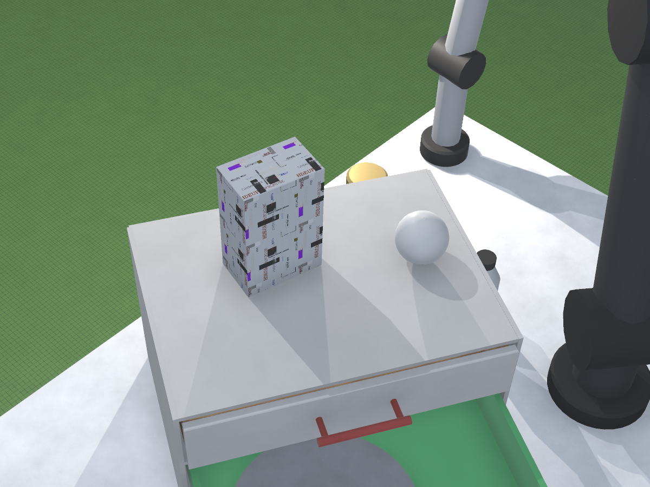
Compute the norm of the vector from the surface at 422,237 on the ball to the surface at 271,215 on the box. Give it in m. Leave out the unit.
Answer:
0.193
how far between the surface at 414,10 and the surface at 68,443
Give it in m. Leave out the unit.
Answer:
2.36
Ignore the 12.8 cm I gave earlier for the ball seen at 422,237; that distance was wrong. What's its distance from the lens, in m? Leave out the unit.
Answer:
1.213
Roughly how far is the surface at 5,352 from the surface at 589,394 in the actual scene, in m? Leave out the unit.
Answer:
1.462
